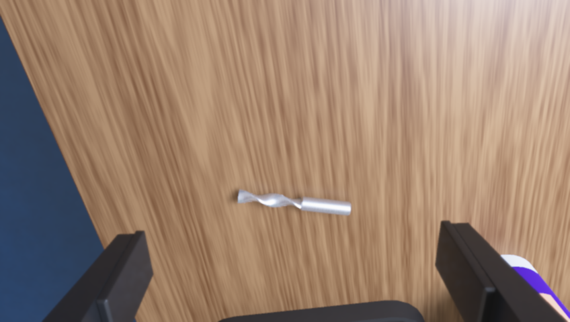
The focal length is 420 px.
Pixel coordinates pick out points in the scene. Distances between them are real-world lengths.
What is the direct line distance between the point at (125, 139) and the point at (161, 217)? 2.9 inches
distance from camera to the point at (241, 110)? 11.9 inches
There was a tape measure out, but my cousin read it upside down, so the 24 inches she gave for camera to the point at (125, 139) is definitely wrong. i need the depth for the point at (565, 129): 12.4 inches
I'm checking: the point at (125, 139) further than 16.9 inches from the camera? nope
